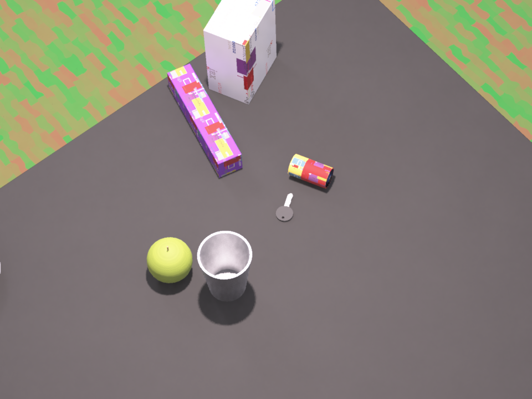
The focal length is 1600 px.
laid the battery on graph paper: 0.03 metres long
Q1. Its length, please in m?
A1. 0.03 metres.

